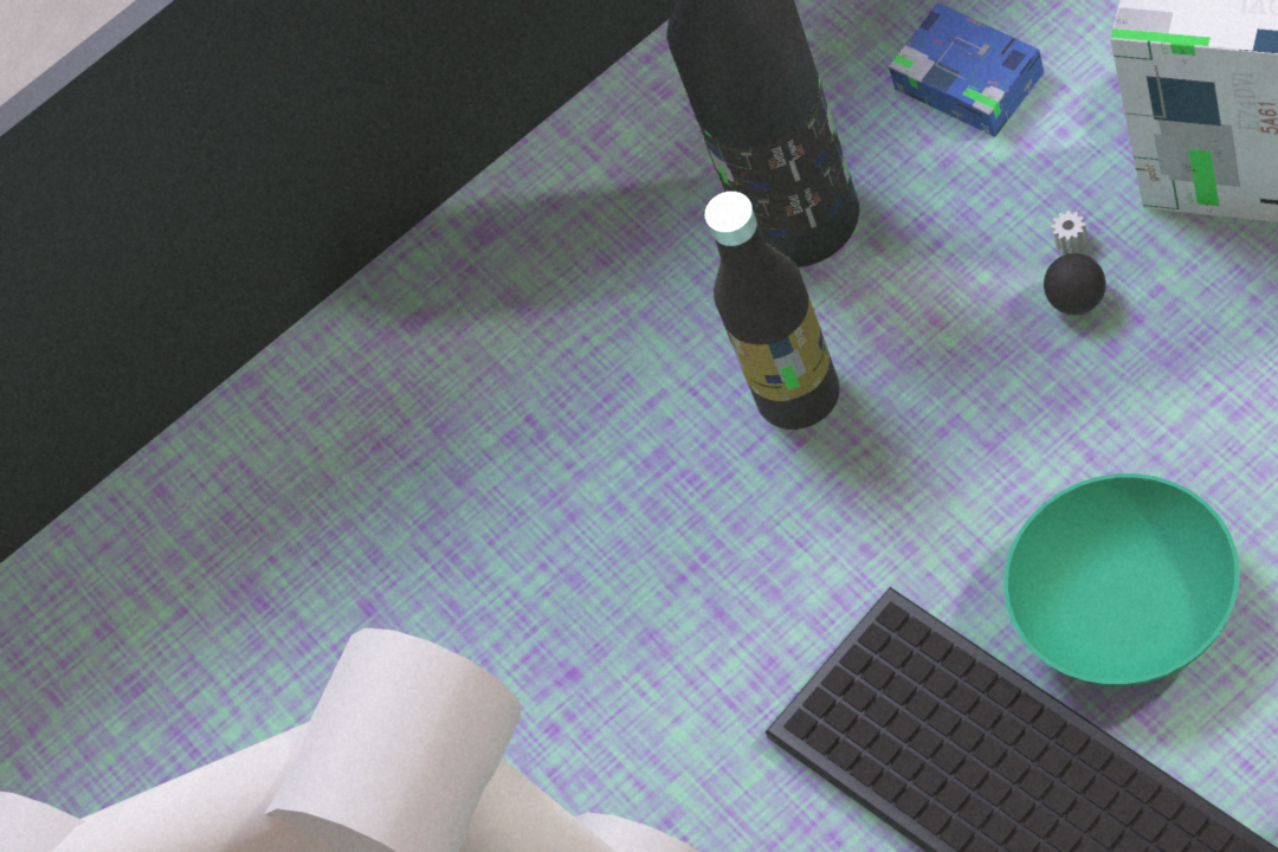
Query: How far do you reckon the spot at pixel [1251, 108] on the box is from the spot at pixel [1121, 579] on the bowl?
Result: Close to 0.32 m.
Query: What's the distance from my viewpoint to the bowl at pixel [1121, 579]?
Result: 2.27 m or so.
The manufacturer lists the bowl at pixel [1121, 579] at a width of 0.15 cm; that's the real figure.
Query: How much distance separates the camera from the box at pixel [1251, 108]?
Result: Roughly 2.27 m.
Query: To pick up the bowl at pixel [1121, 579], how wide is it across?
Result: 0.15 cm can't be right. It looks like about 0.15 m.
